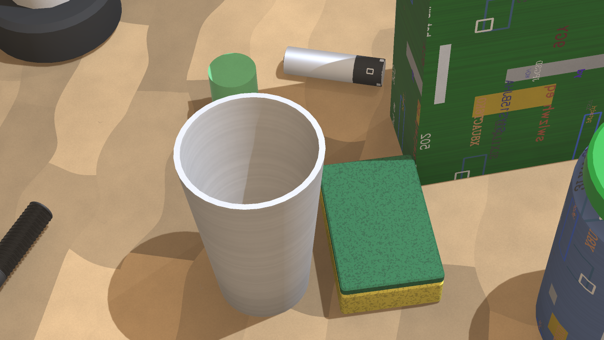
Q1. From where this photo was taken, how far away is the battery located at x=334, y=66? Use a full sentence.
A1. Along the camera's viewing axis, the battery located at x=334, y=66 is 645 millimeters out.

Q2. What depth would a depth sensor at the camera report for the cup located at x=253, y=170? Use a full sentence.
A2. The z-distance from the camera to the cup located at x=253, y=170 is 533 millimeters.

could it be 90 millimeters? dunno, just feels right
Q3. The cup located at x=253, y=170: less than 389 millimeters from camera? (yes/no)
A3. No.

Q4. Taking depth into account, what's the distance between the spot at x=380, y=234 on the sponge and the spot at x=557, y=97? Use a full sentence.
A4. The distance from the spot at x=380, y=234 on the sponge to the spot at x=557, y=97 is 127 millimeters.

